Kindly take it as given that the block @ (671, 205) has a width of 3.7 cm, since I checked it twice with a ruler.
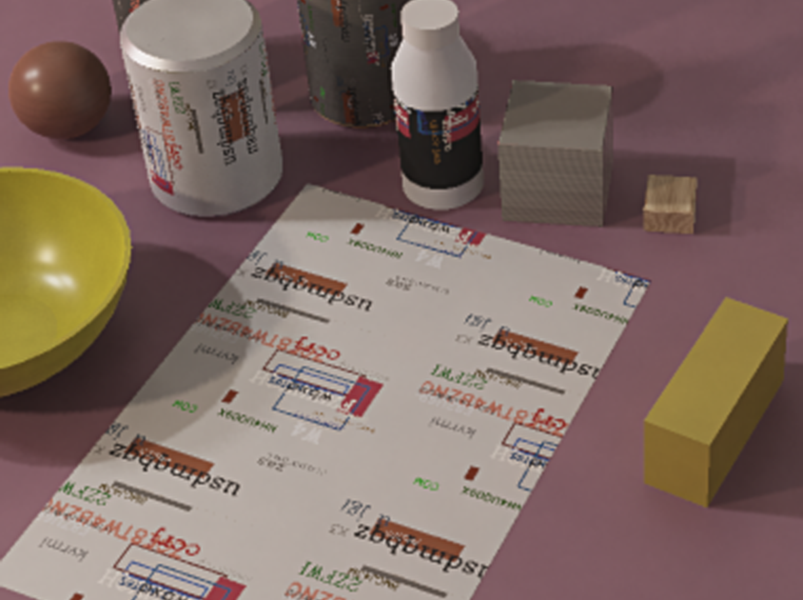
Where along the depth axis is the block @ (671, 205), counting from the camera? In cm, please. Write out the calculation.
Physical size: about 3.7 cm, as given
Endpoints: (645, 202), (695, 206)
Size in the image = sqrt((695 - 645)^2 + (206 - 202)^2) = 50 px
Focal length: about 1940 px
Distance from the camera = focal length * physical size / size in the image = 1940 * 3.7 / 50 = 143.6 cm
